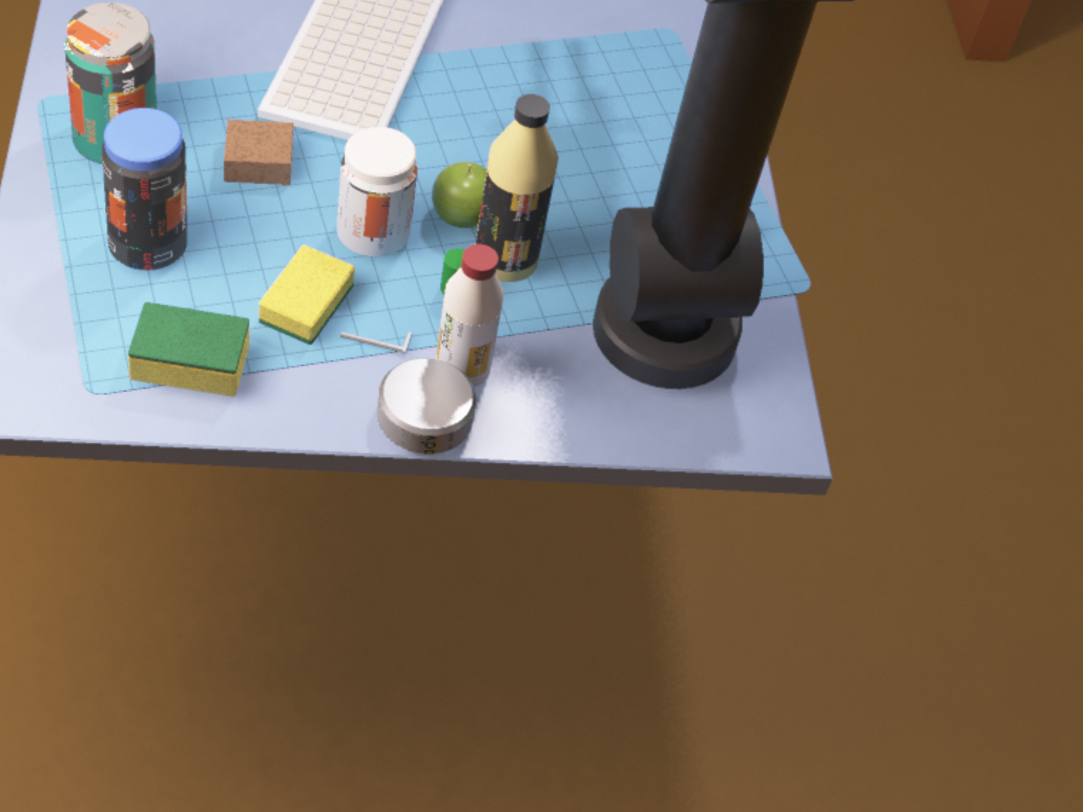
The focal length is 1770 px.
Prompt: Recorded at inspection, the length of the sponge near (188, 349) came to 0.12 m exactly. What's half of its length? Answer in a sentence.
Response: That comes to 0.06 m.

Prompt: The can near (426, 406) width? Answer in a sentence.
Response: Edge to edge, the can near (426, 406) spans 0.1 m.

